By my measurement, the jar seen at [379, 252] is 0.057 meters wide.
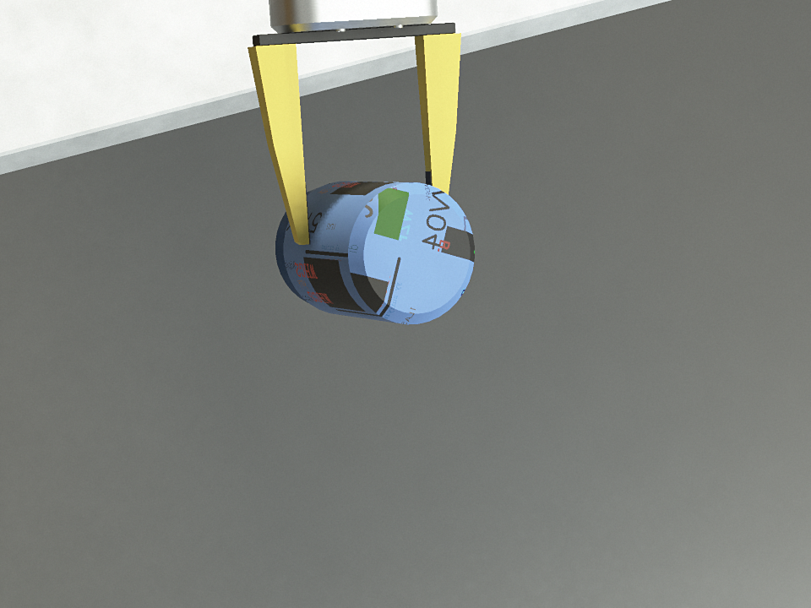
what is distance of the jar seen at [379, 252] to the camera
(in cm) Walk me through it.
Real size ~ 5.7 cm (from the question)
Edge pixels: (373, 319), (376, 182)
Size in pixels = sqrt((376 - 373)**2 + (319 - 182)**2) = 137 px
Focal length ~ 2280 px
Distance = focal length * real size / size in pixels = 2280 * 5.7 / 137 = 94.9 cm
